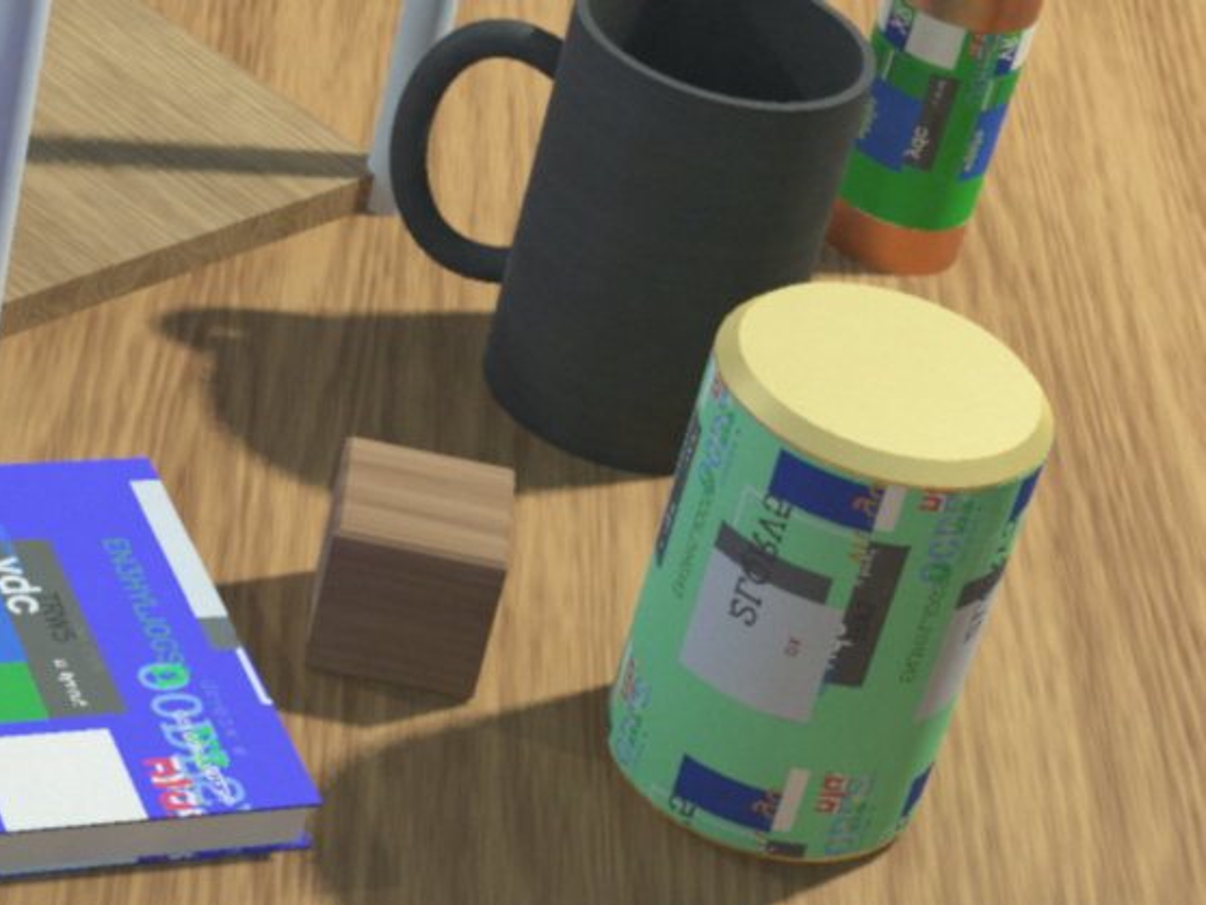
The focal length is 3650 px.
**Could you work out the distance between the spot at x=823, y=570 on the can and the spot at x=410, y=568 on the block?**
4 inches

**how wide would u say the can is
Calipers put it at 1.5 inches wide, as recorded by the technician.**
1.5 inches

